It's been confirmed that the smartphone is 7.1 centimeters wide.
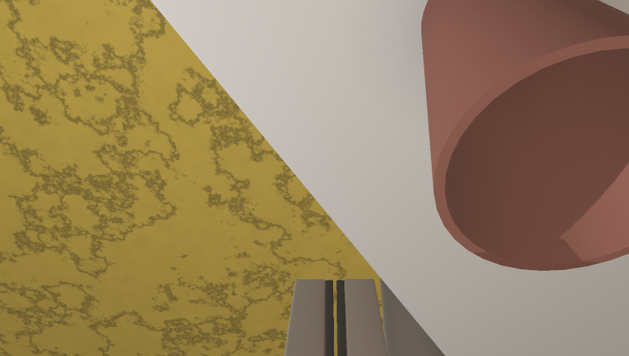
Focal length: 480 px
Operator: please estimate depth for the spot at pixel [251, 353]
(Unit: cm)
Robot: Roughly 176.2 centimeters.
